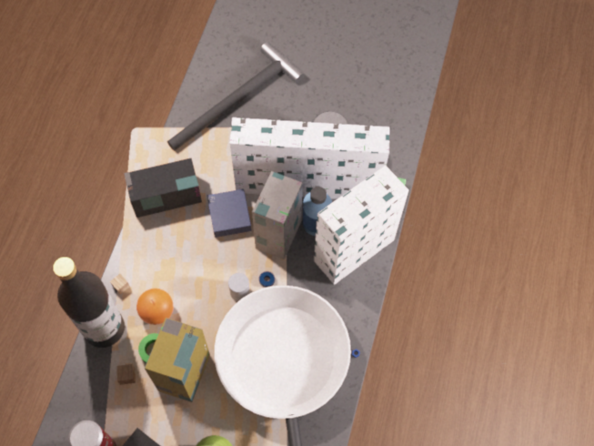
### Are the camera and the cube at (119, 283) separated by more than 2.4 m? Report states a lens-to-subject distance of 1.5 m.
No

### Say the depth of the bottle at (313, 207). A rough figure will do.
1.5 m

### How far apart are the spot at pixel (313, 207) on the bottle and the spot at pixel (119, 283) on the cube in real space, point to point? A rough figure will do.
0.4 m

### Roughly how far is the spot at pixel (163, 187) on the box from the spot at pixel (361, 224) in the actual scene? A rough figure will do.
0.4 m

